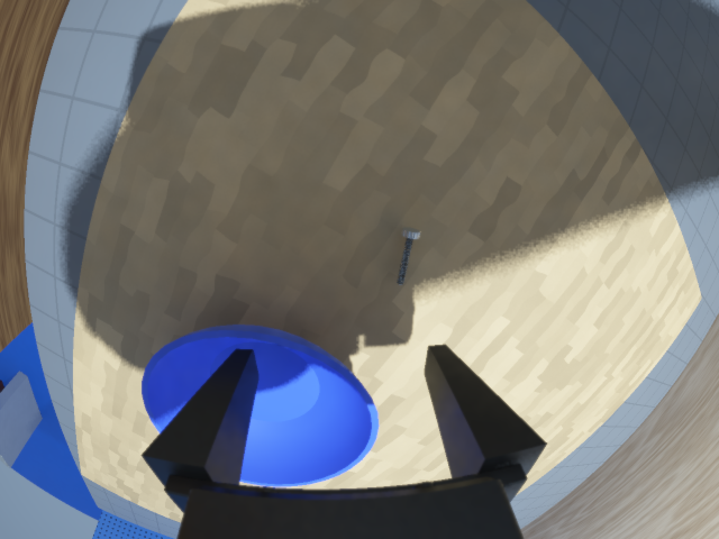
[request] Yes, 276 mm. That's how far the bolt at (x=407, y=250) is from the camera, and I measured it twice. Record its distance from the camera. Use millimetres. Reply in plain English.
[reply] No need to estimate: it's 276 mm.
